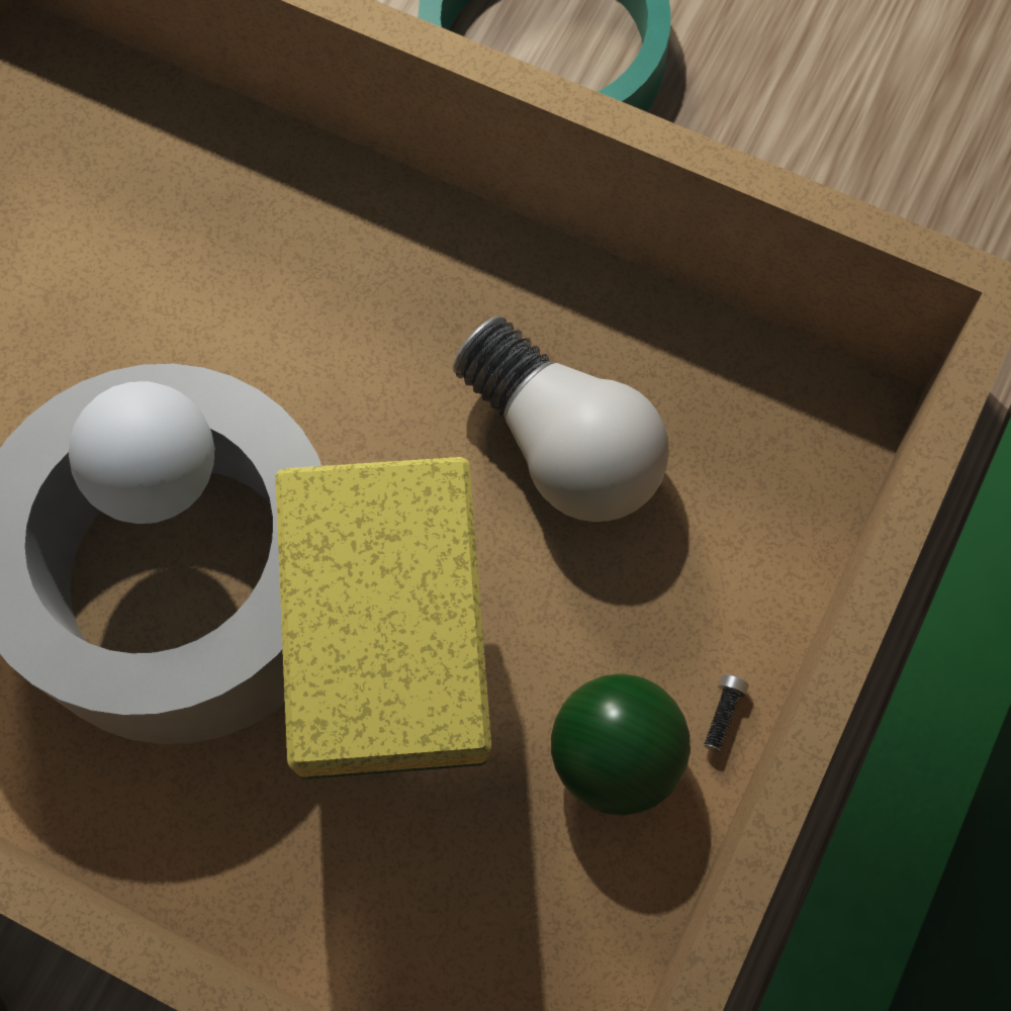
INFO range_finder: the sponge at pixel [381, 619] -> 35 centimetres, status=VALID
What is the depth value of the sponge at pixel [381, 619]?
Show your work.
Distance from the camera = 35.0 cm (as stated)
So the depth is 35.0 cm.
